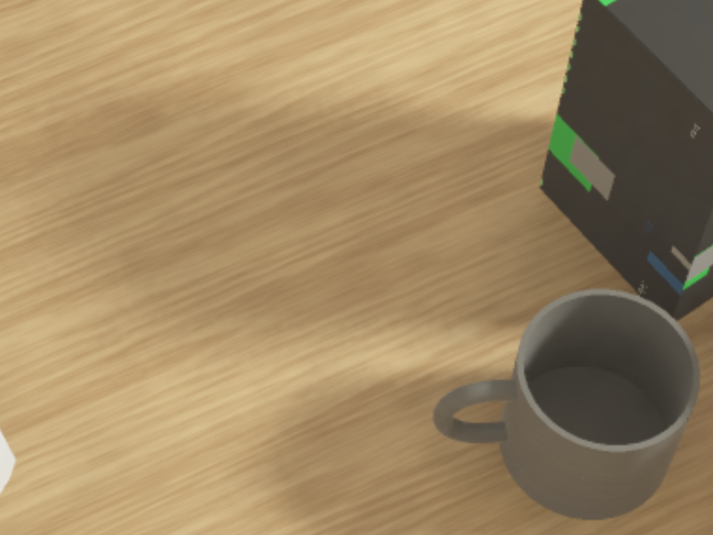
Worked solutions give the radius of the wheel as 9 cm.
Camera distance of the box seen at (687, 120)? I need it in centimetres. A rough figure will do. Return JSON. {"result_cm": 94}
